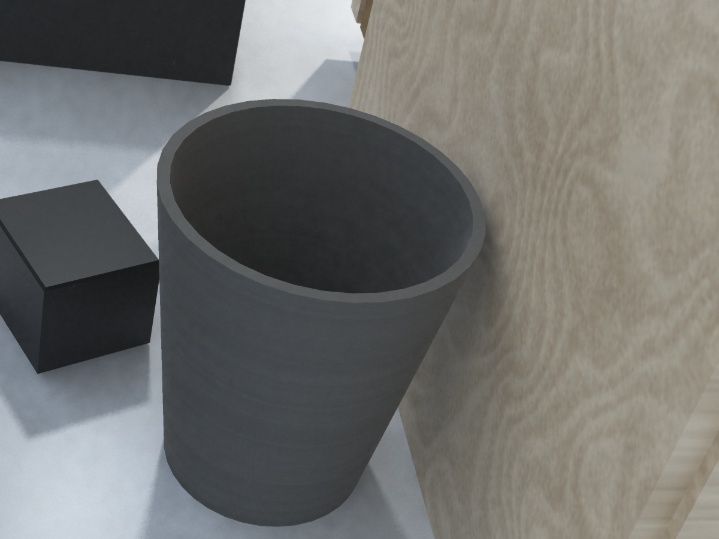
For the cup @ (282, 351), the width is 6.8cm.
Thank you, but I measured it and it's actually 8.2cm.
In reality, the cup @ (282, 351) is 8.2cm wide.
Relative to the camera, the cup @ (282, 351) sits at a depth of 35.6cm.
